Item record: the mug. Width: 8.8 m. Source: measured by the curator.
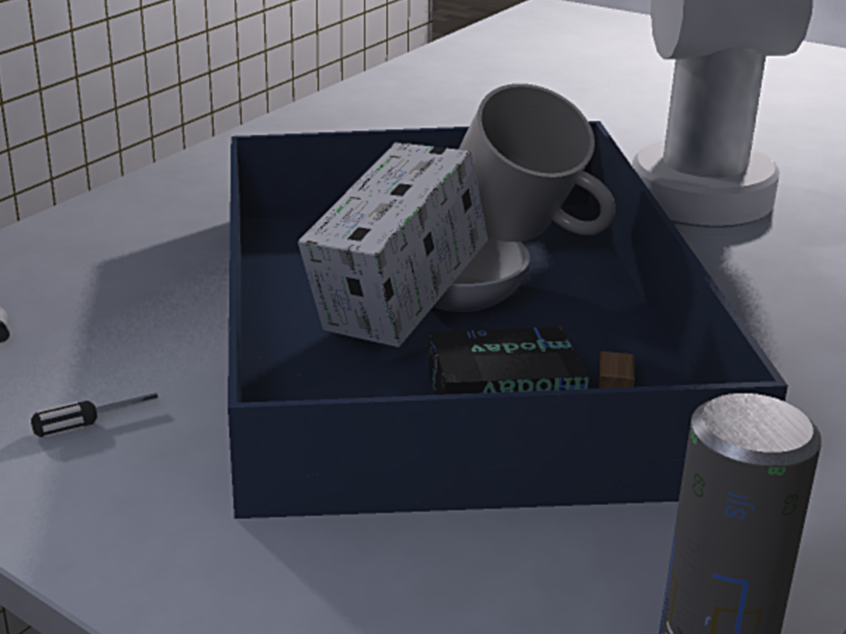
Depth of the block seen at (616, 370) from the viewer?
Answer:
~80.5 centimetres
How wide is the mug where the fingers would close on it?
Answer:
Roughly 8.8 centimetres. The 8.8 m figure must have the wrong number or unit.
